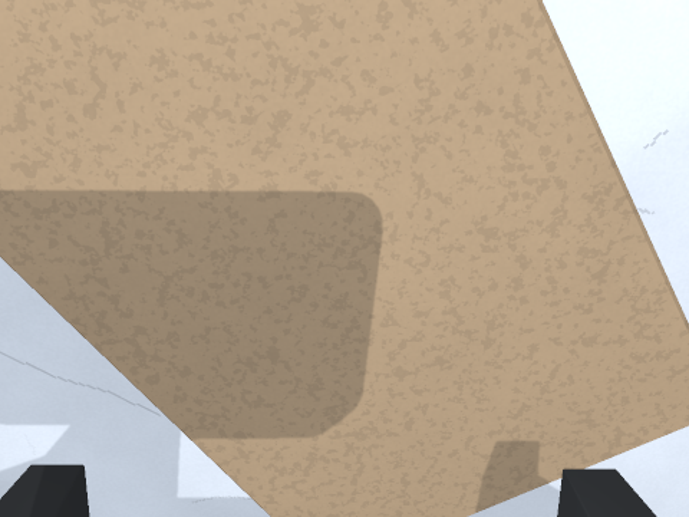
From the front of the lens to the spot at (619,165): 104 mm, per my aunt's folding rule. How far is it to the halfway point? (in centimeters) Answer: 5.2
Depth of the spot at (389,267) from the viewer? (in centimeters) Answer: 9.2
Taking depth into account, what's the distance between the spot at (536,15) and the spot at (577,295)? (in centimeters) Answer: 3.7
